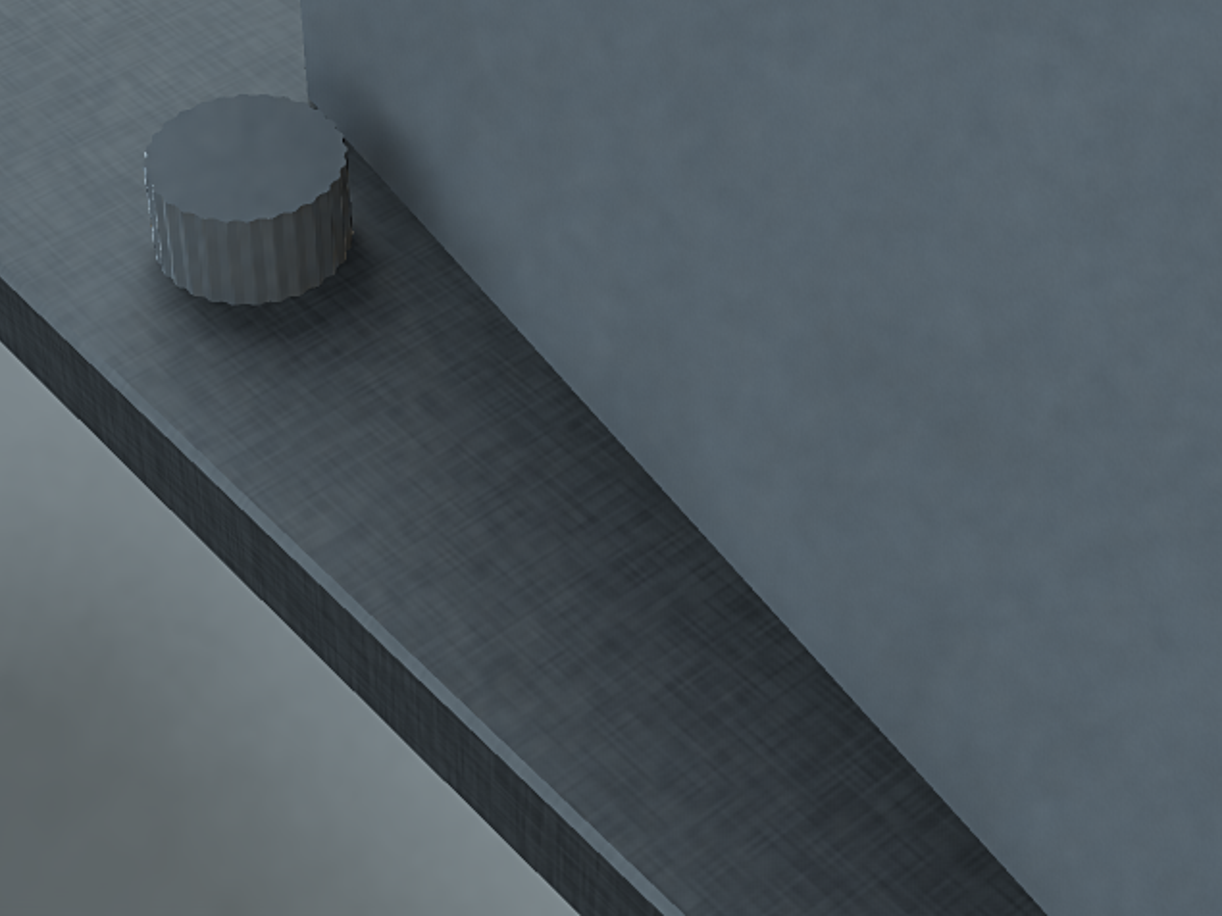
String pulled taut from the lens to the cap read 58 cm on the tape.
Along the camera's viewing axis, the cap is 58 cm out.
